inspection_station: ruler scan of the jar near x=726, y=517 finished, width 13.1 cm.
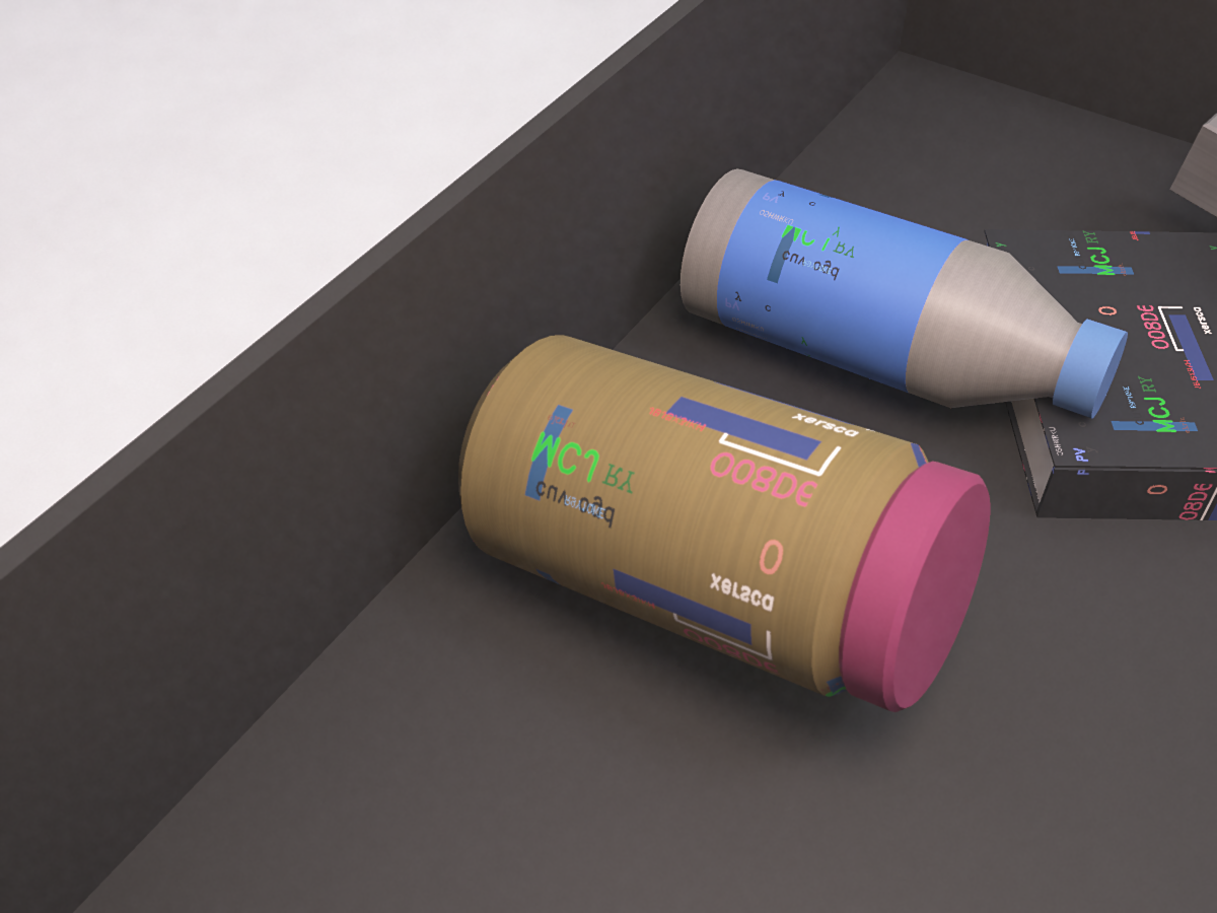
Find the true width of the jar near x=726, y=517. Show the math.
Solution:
Real size ≈ 13.1 cm (your figure)
So the width is 13.1 cm.
